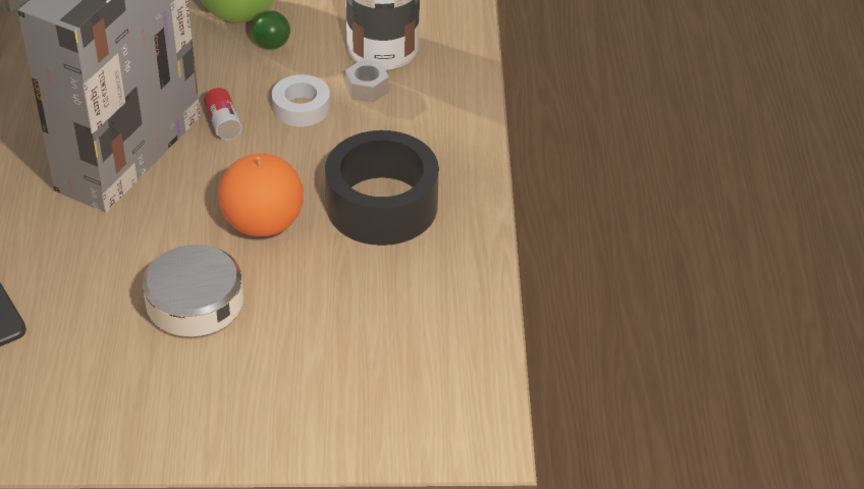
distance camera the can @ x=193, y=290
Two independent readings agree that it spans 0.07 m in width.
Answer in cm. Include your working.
True span = 7.0 cm (as stated)
Edges: (145, 297), (242, 283)
Span in the image = √((242 − 145)² + (297 − 283)²) = 98 px
Focal length ≈ 1610 px
Distance = focal length × true span ÷ span in the image = 1610 × 7.0 ÷ 98 = 115.0 cm
